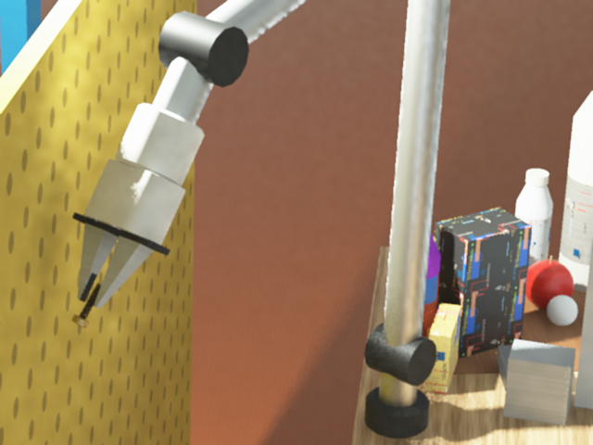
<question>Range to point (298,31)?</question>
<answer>5.47 m</answer>
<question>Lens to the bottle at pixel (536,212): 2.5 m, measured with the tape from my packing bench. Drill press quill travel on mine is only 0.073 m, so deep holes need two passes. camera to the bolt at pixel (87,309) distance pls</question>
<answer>1.67 m</answer>
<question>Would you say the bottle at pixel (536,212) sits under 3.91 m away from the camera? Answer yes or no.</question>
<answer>yes</answer>
